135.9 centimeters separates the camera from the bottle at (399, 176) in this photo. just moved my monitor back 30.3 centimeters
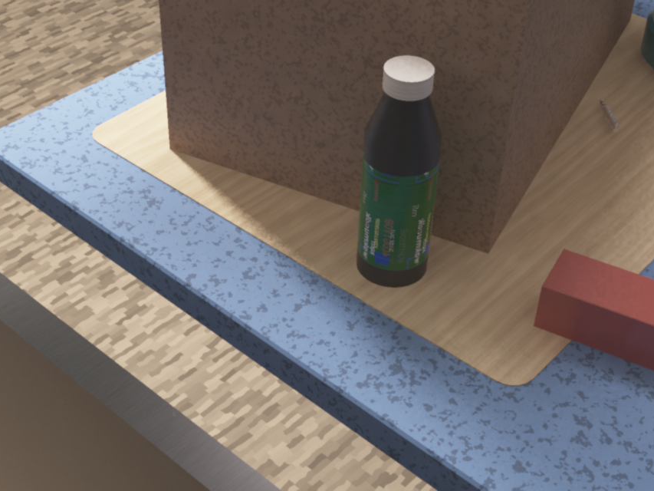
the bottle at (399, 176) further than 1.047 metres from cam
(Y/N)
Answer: Y.
